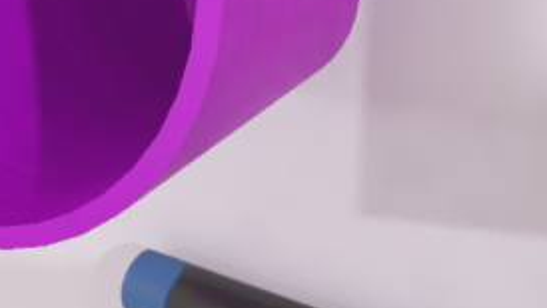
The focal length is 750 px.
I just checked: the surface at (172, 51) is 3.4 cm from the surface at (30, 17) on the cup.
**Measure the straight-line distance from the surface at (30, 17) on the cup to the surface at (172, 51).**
3.4 cm

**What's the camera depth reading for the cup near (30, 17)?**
12 cm

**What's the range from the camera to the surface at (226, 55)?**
7.1 cm

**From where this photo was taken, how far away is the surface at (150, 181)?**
7.3 cm

